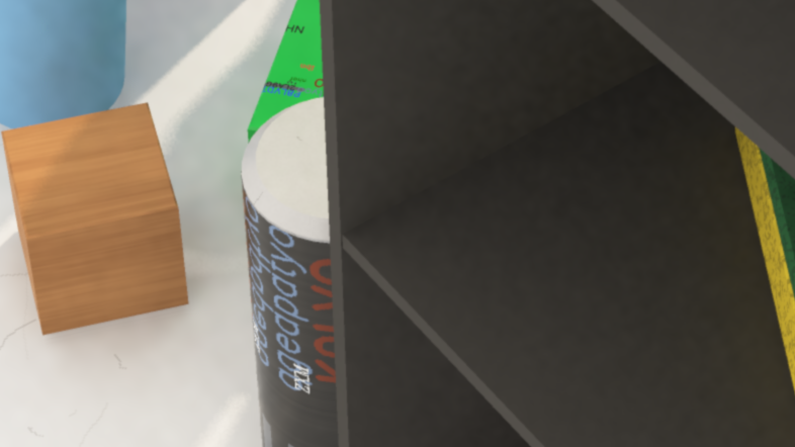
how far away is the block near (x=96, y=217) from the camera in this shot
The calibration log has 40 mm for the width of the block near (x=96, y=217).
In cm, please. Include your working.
True size = 4.0 cm (given)
Edge pixels: (19, 233), (176, 200)
Size in pixels = sqrt((176 - 19)^2 + (233 - 200)^2) = 160 px
Focal length: about 2620 px
Distance from the camera = focal length * true size / size in pixels = 2620 * 4.0 / 160 = 65.5 cm
